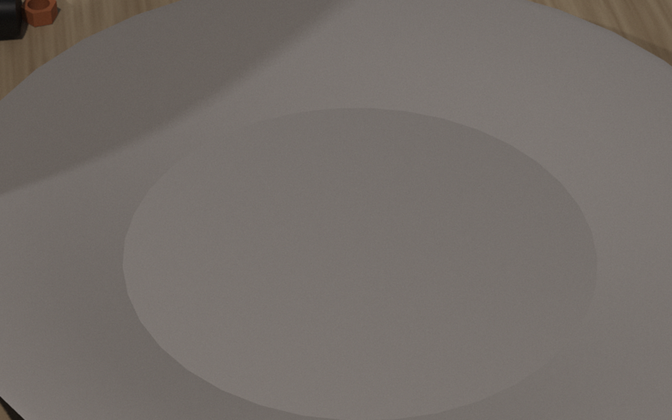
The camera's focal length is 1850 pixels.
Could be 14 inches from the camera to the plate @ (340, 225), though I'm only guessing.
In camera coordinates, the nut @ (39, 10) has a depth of 22.2 inches.
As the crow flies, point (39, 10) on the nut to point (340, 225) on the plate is 5.3 inches.
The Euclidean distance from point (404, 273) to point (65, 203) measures 3.6 inches.
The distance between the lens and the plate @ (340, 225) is 19.2 inches.
